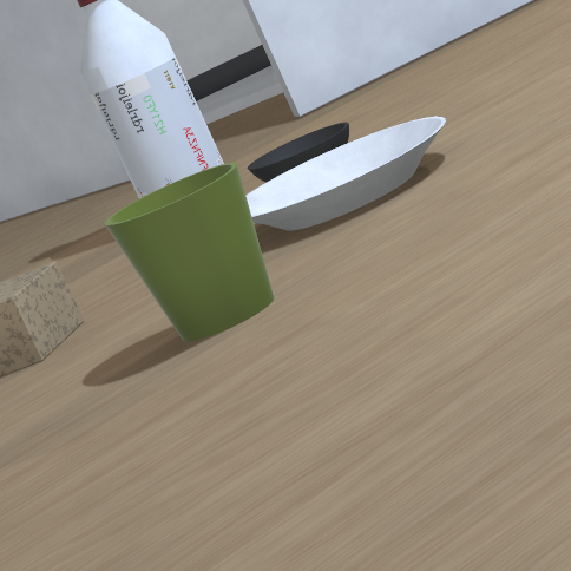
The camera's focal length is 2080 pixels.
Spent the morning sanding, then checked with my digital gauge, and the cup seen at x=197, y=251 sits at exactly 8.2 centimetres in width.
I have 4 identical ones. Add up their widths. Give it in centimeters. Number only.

32.8

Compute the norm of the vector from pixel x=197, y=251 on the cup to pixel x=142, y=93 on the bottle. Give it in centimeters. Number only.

56.5

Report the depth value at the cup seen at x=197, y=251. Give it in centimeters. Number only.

135.2

